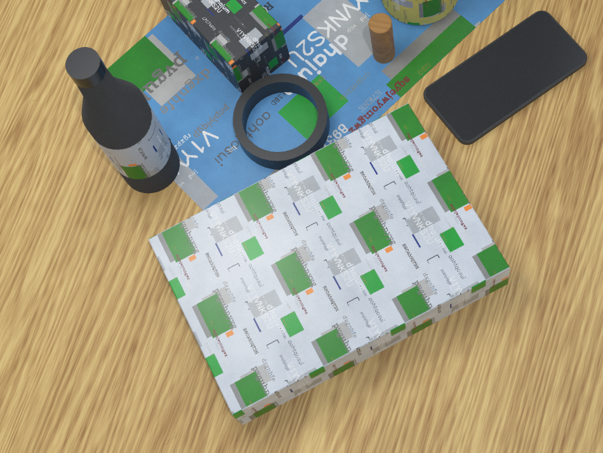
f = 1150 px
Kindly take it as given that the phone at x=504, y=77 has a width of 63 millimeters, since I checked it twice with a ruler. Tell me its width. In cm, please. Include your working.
Physical size ~ 6.3 cm (given)
Answer: 6.3 cm
